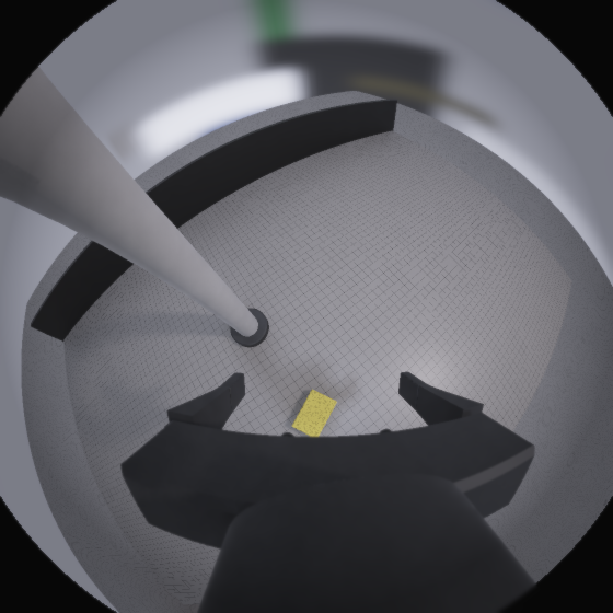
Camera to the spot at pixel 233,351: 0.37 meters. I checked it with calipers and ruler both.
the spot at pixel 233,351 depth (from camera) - 0.37 meters
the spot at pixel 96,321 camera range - 0.432 meters
